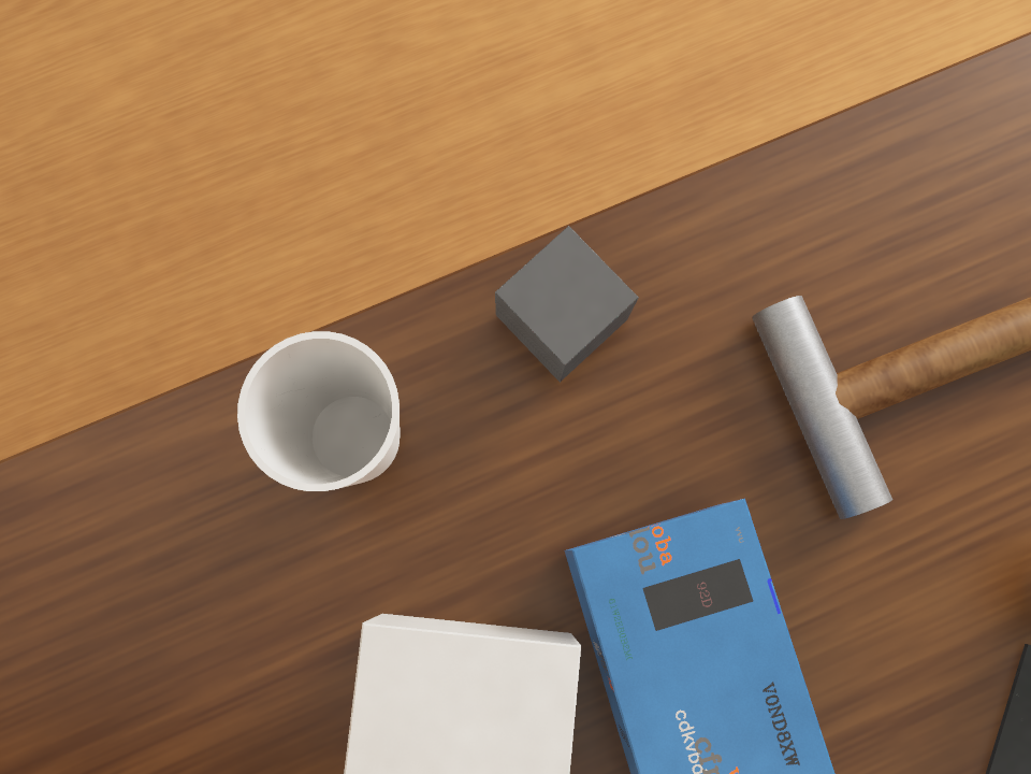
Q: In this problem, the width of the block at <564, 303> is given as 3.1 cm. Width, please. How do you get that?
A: Actual size = 3.1 cm, as given
Answer: 3.1 cm
